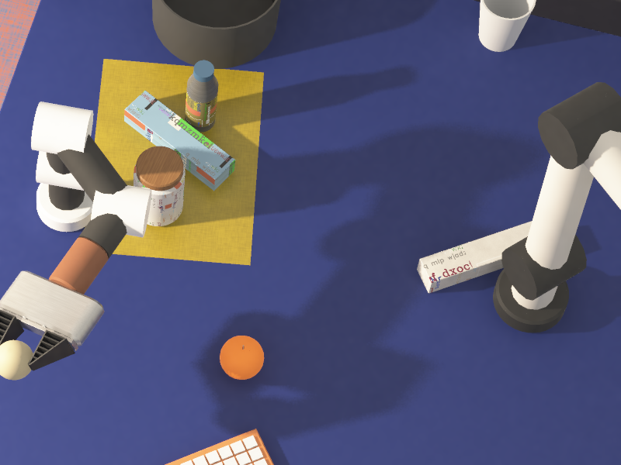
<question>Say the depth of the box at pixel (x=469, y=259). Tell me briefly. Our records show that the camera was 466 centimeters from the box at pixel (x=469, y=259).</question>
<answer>The camera sees the box at pixel (x=469, y=259) at a depth of 466 centimeters.</answer>
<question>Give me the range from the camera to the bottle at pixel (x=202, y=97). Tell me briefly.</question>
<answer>The bottle at pixel (x=202, y=97) is at a depth of 469 centimeters.</answer>
